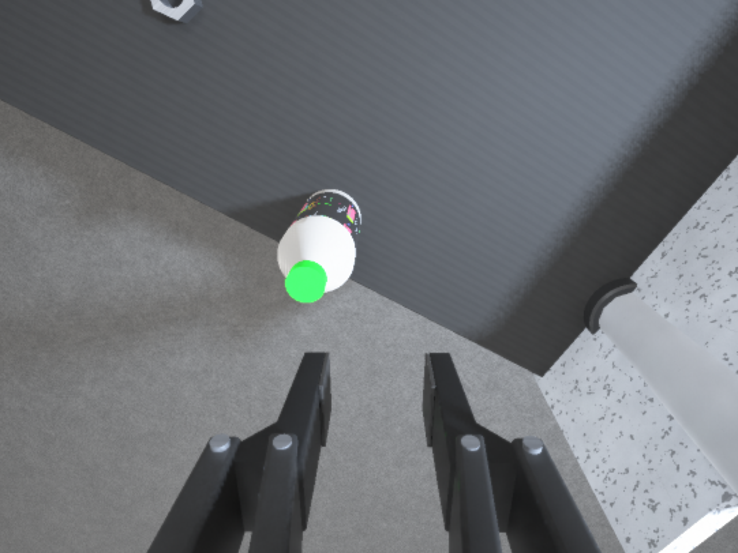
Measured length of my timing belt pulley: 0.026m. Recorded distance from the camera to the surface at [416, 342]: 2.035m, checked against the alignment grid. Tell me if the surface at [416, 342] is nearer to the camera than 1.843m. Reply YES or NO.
NO
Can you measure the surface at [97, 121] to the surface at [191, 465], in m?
It comes to 2.253m.
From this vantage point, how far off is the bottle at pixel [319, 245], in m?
The depth is 0.472m.
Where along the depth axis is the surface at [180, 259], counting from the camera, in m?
1.897m from the camera.
